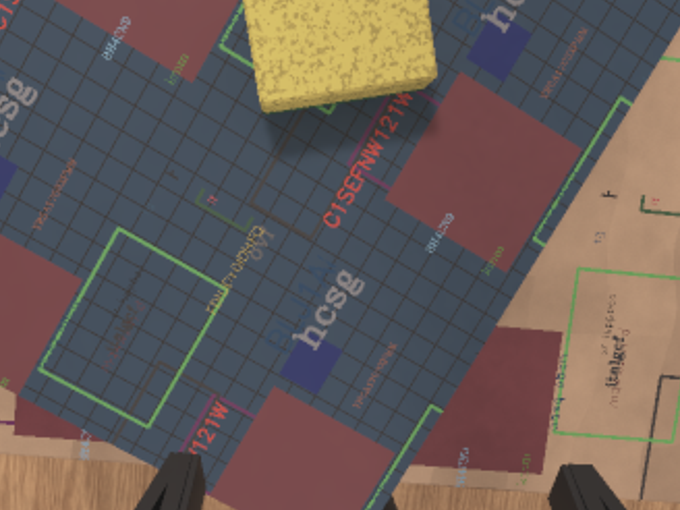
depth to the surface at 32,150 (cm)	34.6
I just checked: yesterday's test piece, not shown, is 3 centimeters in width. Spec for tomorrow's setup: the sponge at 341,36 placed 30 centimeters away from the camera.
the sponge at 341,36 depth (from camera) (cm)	32.8
